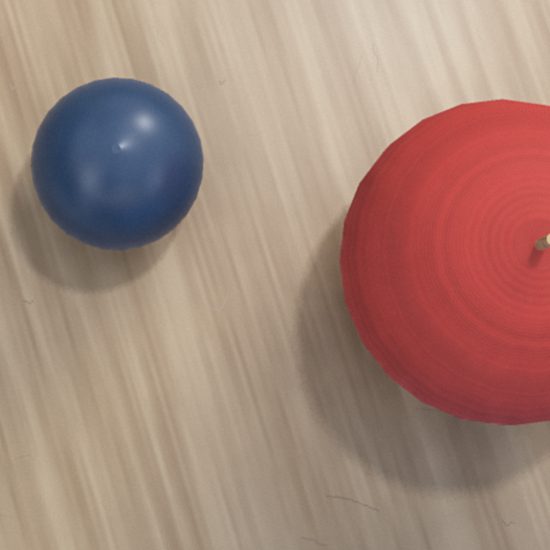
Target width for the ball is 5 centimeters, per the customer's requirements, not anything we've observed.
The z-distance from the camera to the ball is 36.9 centimeters.
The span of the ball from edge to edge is 4.2 centimeters.
